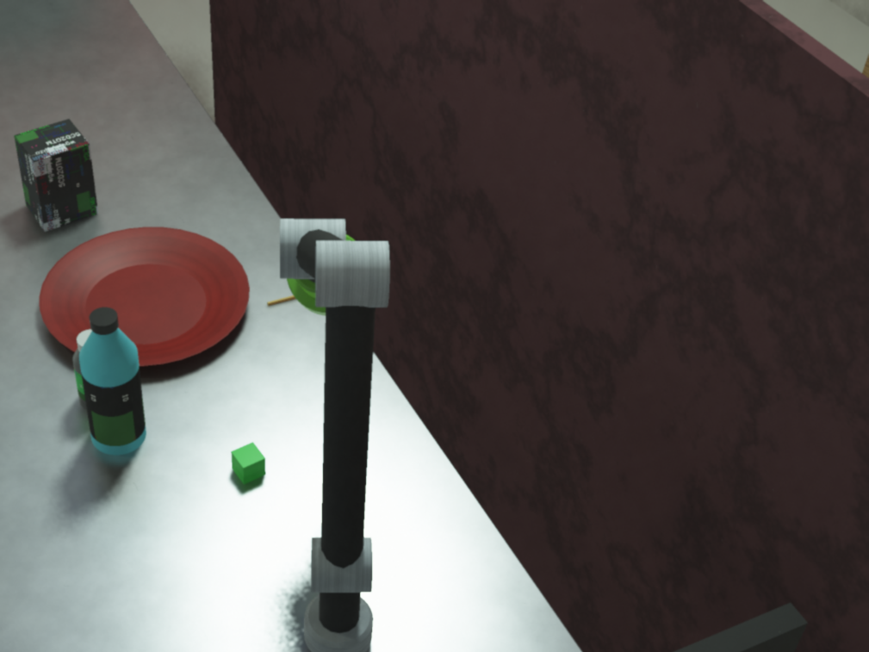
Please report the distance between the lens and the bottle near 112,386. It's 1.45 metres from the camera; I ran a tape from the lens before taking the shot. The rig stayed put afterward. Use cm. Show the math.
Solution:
Distance = 145.0 cm (your figure)
No estimate is needed, so the answer is 145.0 cm.
